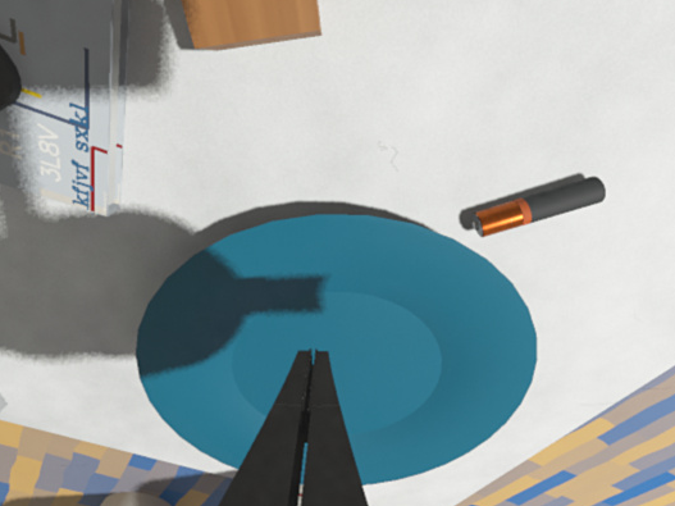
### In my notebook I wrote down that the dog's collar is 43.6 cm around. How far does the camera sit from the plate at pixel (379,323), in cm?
15.6 cm.

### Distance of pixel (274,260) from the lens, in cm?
12.8 cm.

